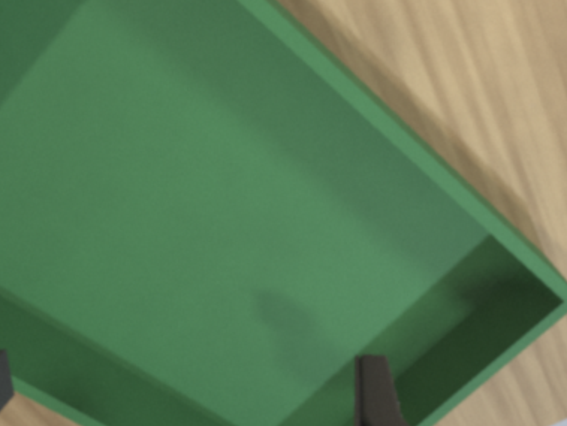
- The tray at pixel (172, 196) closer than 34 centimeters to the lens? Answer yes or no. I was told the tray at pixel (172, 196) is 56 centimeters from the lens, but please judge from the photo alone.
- Yes.
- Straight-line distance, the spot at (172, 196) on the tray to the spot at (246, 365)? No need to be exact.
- 9 centimeters.
